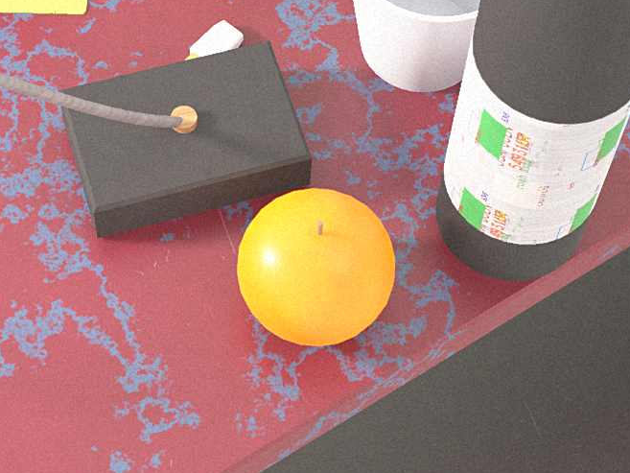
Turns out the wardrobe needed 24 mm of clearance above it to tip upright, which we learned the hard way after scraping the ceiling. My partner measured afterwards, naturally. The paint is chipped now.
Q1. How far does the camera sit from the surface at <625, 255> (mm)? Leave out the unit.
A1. 1932

